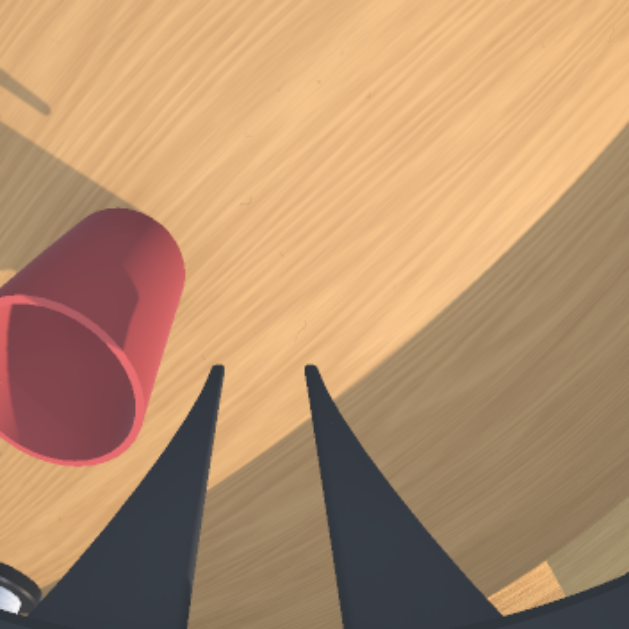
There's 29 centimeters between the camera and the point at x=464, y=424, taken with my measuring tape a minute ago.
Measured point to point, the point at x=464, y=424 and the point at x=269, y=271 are 16.6 centimeters apart.
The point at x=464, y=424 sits 29 centimeters from the camera.
